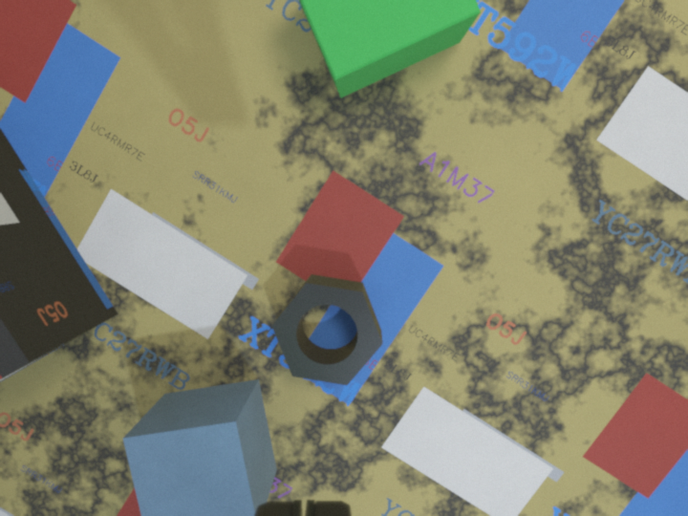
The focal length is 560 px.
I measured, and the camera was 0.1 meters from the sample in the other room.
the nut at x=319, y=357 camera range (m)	0.23
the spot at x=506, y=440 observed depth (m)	0.24
